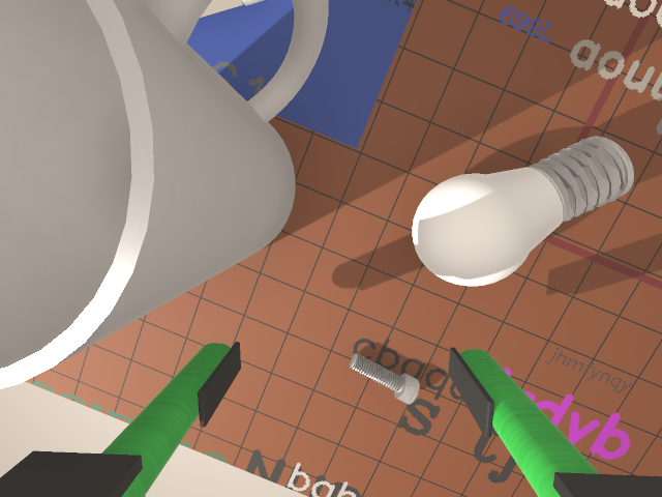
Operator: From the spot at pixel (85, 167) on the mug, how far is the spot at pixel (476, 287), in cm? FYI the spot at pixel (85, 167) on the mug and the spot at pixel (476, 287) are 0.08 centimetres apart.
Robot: About 17.1 centimetres, going by the photo. Is 0.08 centimetres a typo?
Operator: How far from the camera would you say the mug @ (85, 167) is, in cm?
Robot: It's about 11.6 centimetres away.
